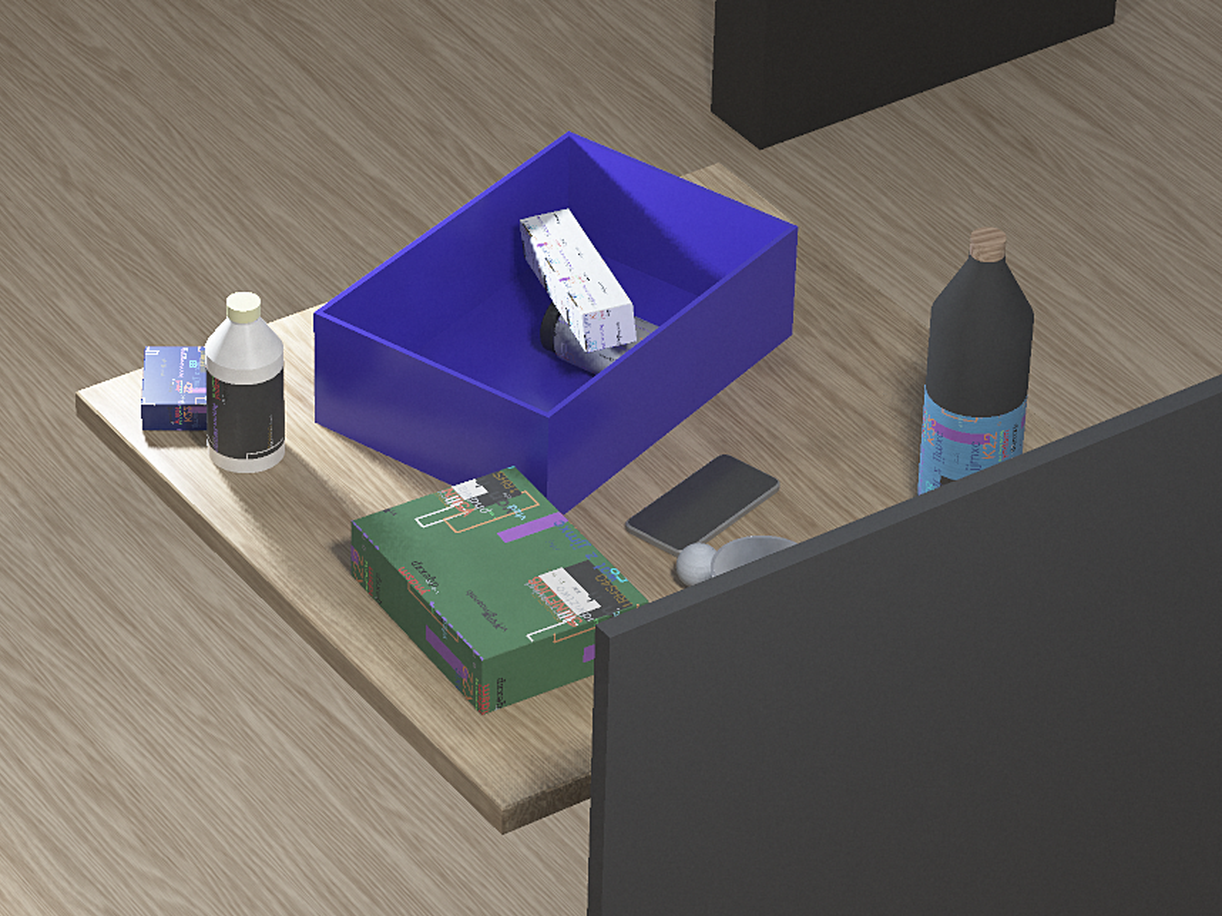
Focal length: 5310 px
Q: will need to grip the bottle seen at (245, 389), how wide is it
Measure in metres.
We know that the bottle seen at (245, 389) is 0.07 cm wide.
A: Roughly 0.07 metres. The 0.07 cm figure must have the wrong number or unit.
